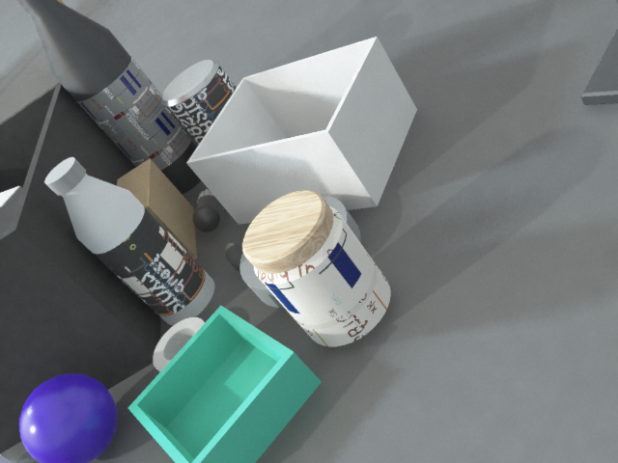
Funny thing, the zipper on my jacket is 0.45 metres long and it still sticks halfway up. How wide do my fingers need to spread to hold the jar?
0.067 metres.
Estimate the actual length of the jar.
0.112 metres.
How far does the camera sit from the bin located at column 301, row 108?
0.705 metres.
